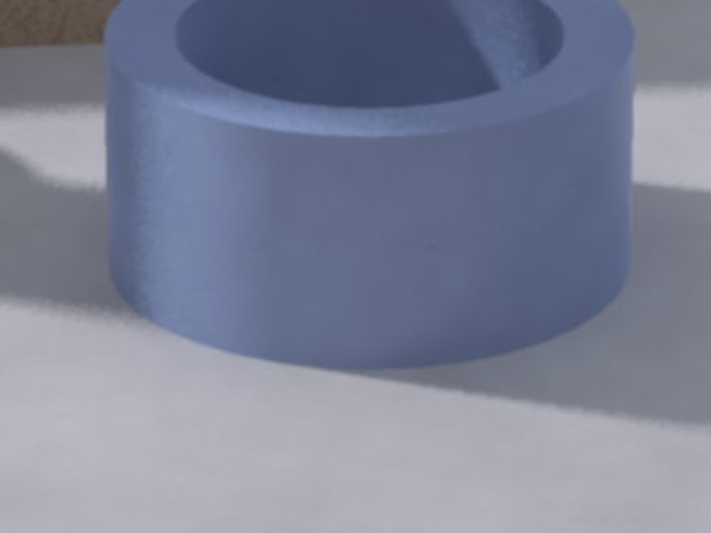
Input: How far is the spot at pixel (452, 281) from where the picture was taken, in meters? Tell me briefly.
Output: The camera is 1.23 m from the spot at pixel (452, 281).
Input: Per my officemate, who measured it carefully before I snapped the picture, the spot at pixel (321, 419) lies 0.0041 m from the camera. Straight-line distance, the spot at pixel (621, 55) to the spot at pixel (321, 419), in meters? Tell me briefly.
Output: About 0.1 m apart.
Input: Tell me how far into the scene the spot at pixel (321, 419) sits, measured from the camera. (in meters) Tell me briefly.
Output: 0.0041 m can't be right. It looks like about 1.21 m.
